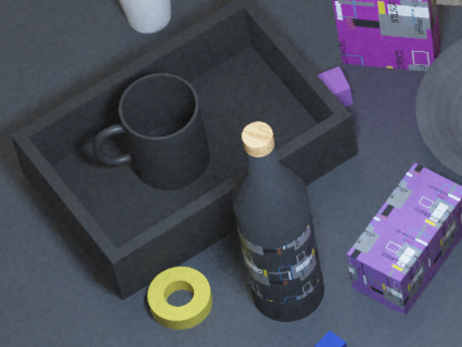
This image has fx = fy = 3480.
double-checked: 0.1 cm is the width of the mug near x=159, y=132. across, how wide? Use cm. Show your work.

0.1 cm can't be right, so I'll go by the picture.
Depth ≈ 369.9 cm
Opposite edges: (119, 109), (208, 152)
Span in the image = √((208 - 119)² + (152 - 109)²) = 99 px
Physical span = depth × span in the image / focal length = 369.9 × 99 / 3480 = 10.5 cm
